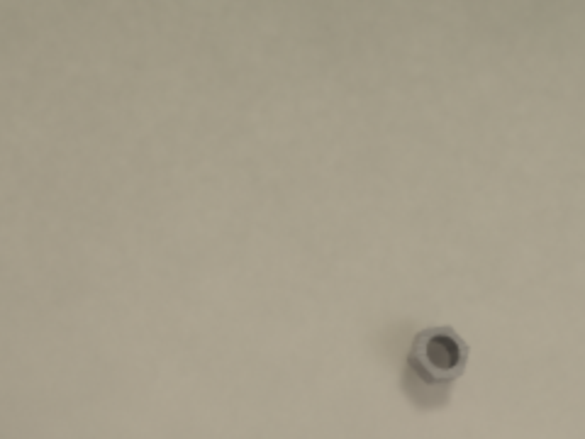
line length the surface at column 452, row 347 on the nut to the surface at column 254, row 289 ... 5.2 cm.
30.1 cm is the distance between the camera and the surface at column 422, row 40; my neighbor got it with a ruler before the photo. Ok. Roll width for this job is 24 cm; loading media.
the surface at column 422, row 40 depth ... 30.1 cm.
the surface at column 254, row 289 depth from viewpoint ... 26.2 cm.
